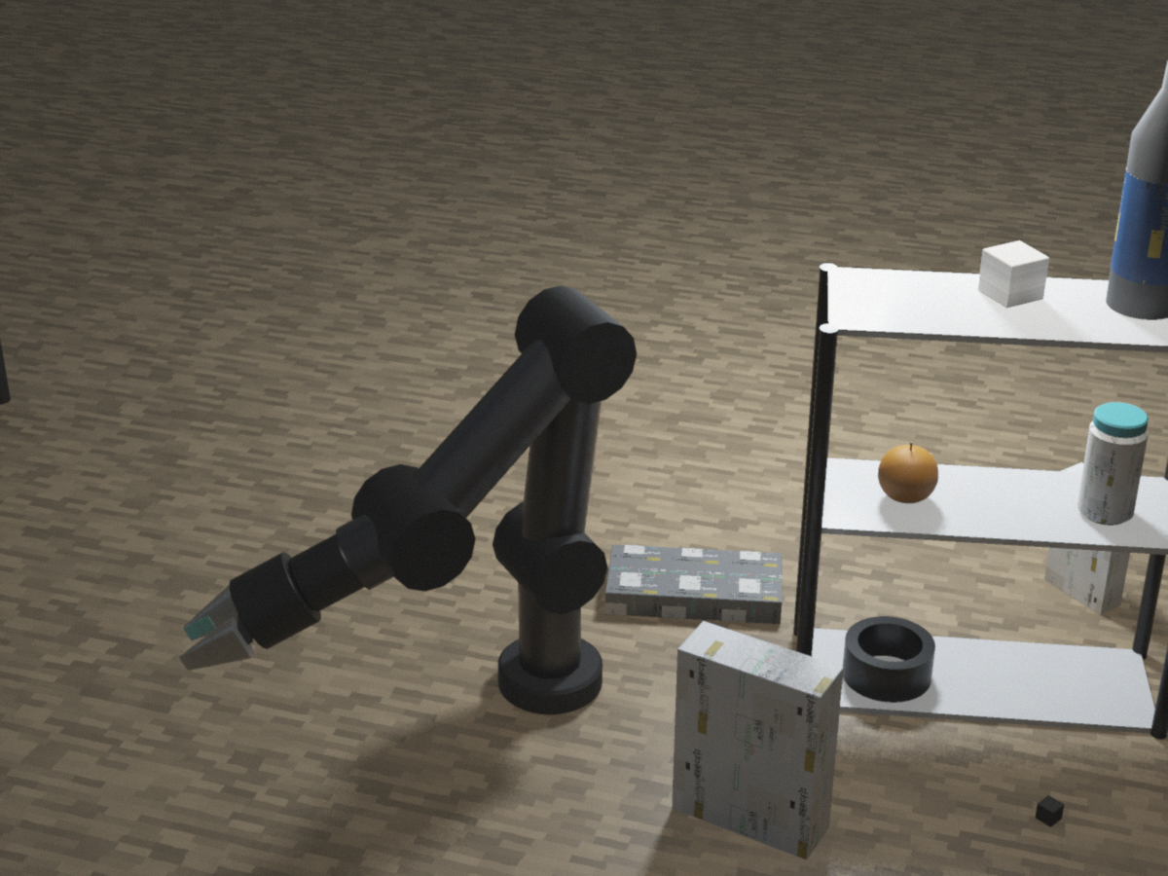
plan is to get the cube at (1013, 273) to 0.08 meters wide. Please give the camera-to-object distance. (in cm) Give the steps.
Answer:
Real size ≈ 6.8 cm
Opposite edges: (980, 270), (1045, 278)
Size in pixels = √((1045 - 980)² + (278 - 270)²) = 65 px
Focal length ≈ 1870 px
Distance = focal length × real size / size in pixels = 1870 × 6.8 / 65 = 195.6 cm
